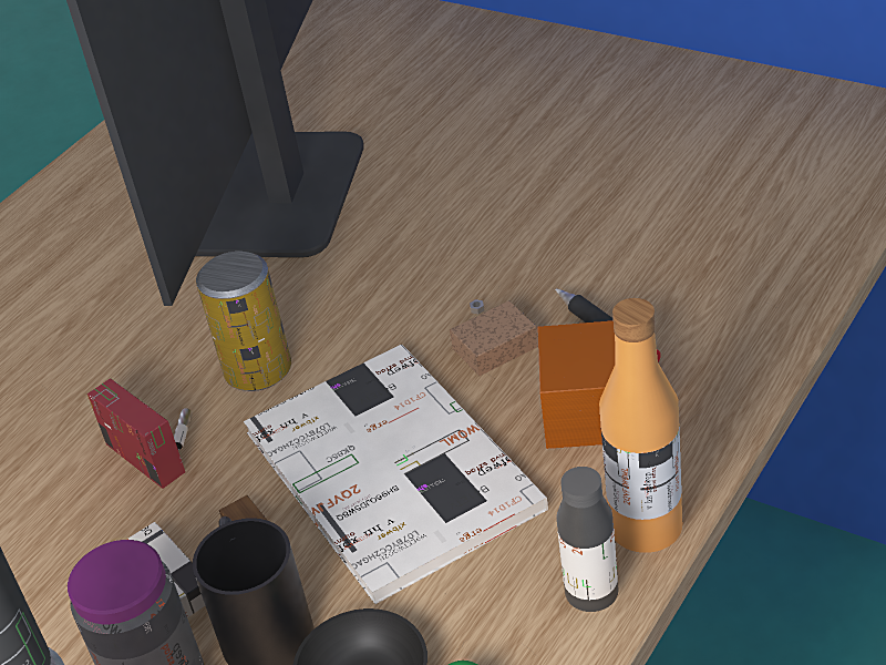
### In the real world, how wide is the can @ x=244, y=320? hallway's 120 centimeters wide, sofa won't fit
6.3 centimeters

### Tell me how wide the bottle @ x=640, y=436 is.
5.7 centimeters

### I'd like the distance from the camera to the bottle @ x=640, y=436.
114.7 centimeters

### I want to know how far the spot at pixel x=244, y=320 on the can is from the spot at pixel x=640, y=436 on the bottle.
41.1 centimeters

